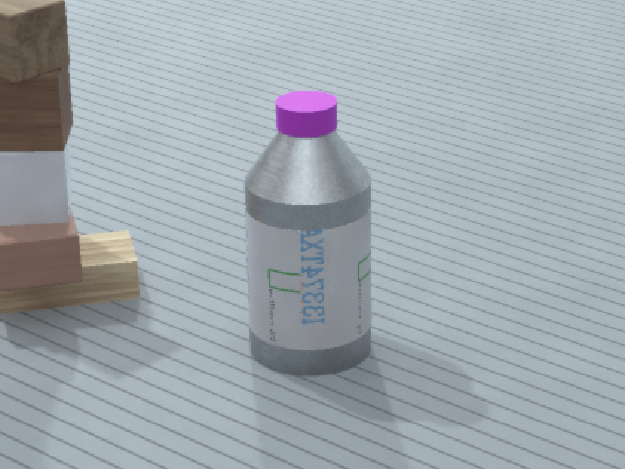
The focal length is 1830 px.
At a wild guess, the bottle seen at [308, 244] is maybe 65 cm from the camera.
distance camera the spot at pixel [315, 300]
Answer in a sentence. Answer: It's 90 cm away.
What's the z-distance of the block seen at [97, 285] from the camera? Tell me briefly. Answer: Somewhere near 99 cm.
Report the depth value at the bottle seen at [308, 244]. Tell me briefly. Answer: Roughly 89 cm from the viewpoint.
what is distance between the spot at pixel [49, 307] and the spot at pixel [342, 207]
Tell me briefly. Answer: Roughly 20 cm.
